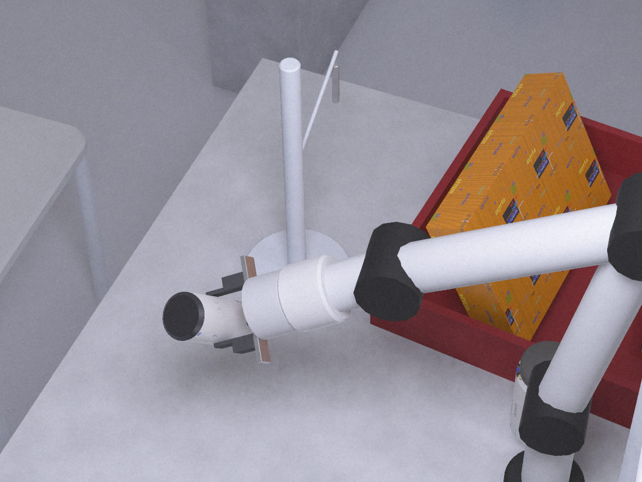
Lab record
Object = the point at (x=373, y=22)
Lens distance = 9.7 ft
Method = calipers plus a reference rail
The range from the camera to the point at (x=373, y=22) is 9.7 ft.
